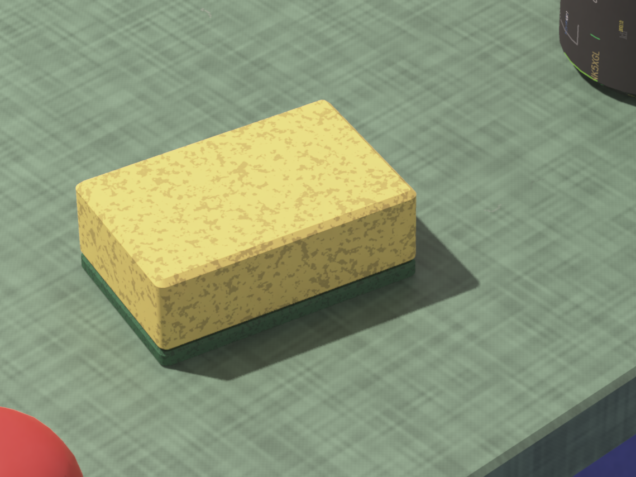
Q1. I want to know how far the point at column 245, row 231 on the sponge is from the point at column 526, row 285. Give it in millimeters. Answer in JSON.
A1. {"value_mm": 99}

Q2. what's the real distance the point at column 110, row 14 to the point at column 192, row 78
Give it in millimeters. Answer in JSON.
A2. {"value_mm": 51}

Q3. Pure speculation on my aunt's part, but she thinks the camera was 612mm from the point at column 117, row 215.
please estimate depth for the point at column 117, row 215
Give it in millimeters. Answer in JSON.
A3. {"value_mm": 1006}

